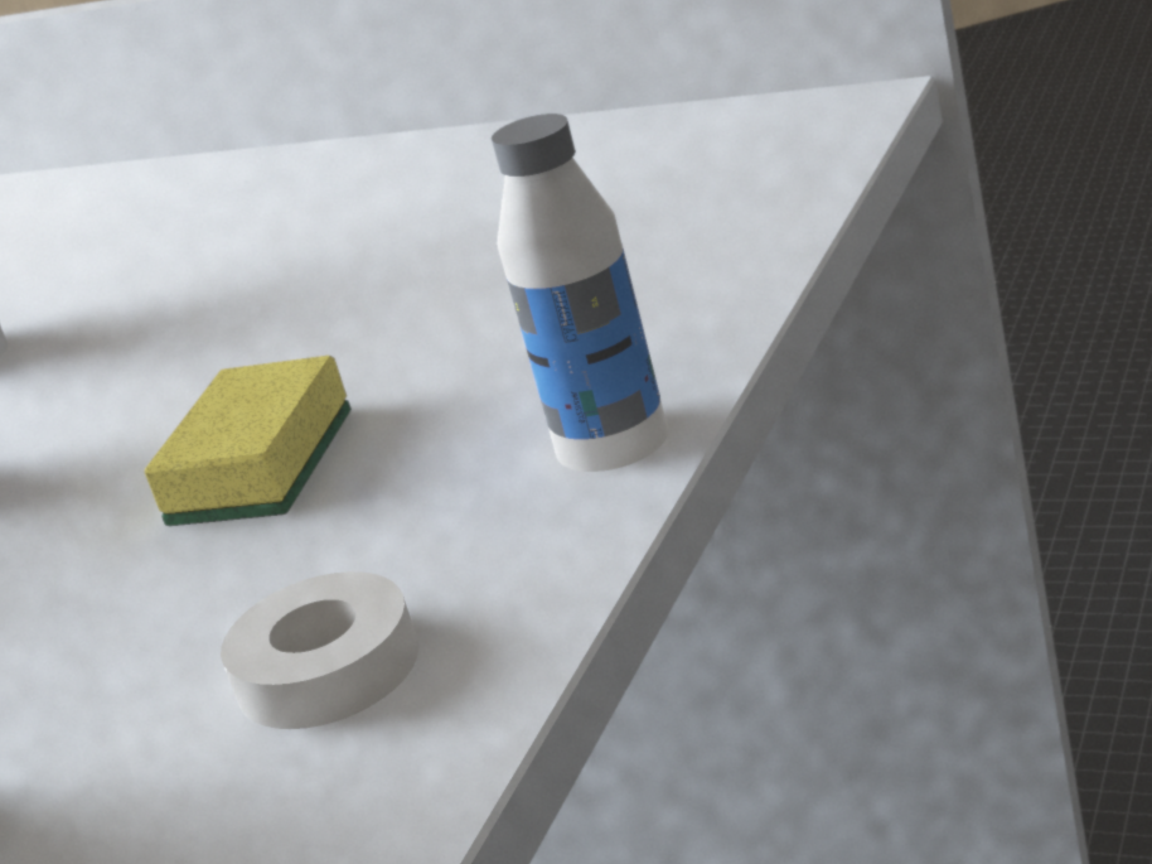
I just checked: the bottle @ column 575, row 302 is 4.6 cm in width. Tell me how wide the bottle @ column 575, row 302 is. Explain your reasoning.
Physical size = 4.6 cm (given)
No estimate is needed, so the answer is 4.6 cm.
